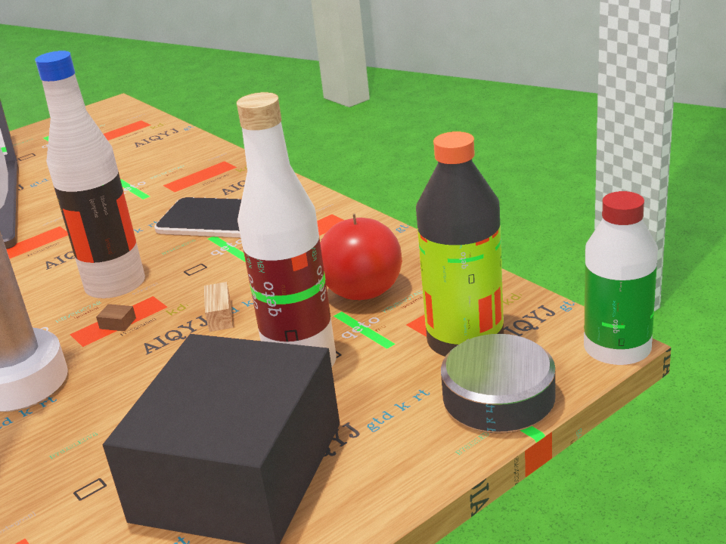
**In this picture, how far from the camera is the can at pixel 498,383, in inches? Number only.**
27.5

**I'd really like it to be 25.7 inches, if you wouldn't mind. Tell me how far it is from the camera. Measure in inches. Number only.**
27.5

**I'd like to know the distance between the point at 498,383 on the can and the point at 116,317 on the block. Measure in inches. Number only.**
14.5

